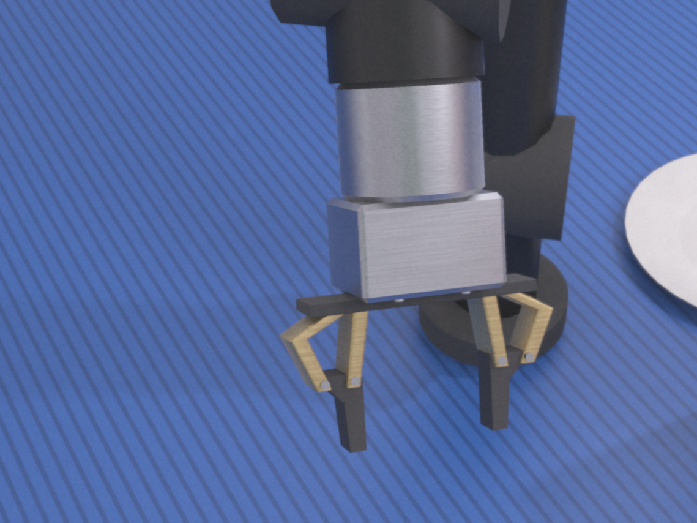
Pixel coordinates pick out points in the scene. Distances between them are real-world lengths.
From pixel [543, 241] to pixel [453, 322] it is 16.4 centimeters.
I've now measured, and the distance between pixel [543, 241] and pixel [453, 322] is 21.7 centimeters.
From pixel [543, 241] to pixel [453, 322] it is 21.7 centimeters.
